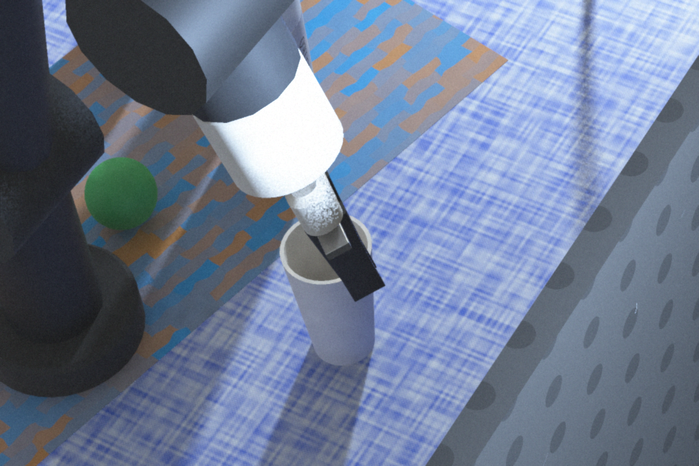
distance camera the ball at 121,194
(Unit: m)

around 1.85 metres

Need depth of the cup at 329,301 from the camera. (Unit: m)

around 1.71 metres

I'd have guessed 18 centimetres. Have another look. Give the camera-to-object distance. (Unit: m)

around 1.71 metres

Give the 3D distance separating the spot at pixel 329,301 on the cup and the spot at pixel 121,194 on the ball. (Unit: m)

around 0.23 metres

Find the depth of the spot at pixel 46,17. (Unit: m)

around 2.06 metres

